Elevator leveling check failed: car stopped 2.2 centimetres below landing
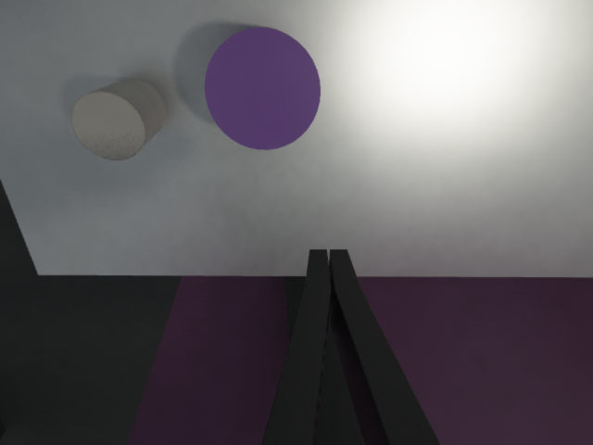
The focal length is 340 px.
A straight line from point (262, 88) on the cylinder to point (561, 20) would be 19.1 centimetres long.
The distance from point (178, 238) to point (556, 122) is 28.9 centimetres.
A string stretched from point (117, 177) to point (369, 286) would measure 69.7 centimetres.
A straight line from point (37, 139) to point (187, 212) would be 10.3 centimetres long.
